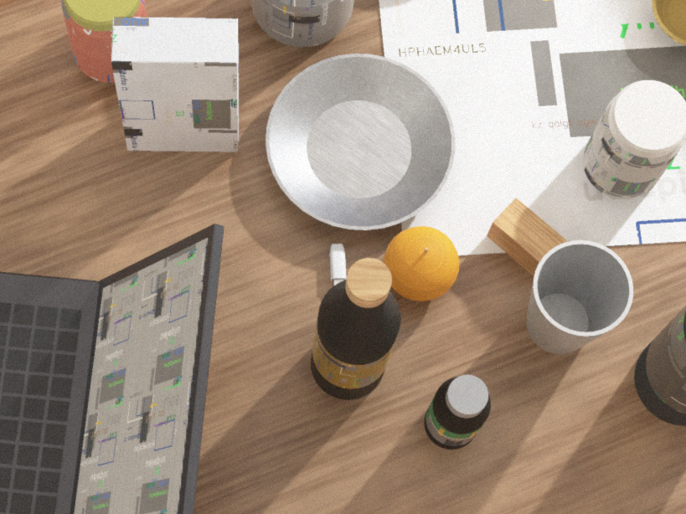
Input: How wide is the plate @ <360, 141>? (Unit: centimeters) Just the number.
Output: 15.5
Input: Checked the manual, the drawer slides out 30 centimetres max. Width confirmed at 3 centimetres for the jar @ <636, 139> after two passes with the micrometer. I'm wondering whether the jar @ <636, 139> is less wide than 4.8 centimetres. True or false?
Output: True.
